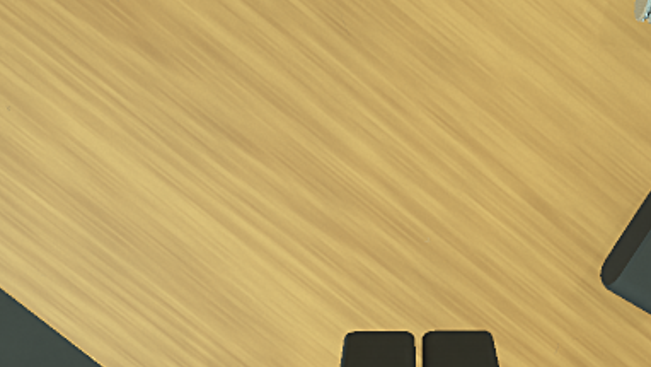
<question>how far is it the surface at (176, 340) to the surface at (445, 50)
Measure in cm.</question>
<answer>13.6</answer>
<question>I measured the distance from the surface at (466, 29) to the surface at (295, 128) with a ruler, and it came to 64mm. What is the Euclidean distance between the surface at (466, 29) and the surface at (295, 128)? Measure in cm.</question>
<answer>6.4</answer>
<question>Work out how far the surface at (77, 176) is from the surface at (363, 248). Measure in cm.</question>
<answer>10</answer>
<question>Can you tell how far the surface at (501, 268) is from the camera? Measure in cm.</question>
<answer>24.3</answer>
